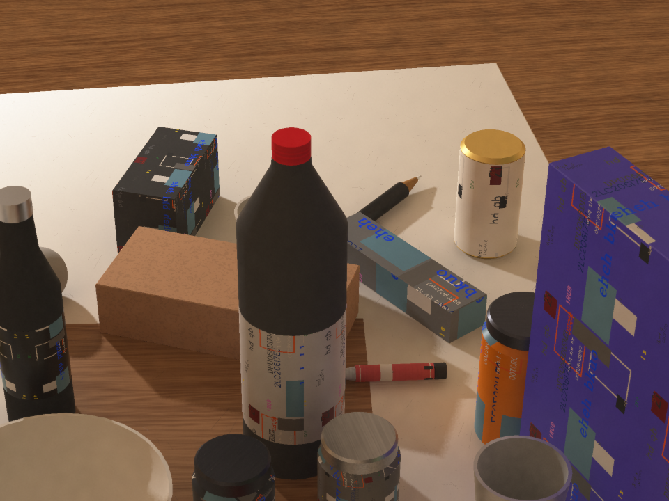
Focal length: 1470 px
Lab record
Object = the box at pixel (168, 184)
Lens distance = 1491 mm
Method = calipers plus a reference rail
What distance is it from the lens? 1491 mm
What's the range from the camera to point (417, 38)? 3446 mm
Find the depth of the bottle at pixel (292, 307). 1145 mm
